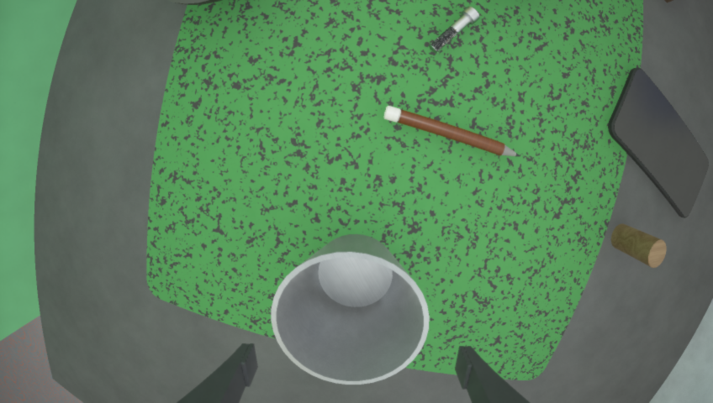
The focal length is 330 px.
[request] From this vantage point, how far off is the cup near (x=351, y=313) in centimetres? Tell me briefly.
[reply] About 25 cm from the camera.
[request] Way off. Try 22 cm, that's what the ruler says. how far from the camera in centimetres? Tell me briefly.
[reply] According to the information above, 22 cm.
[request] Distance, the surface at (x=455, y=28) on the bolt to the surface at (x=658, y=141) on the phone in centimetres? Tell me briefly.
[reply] 19 cm
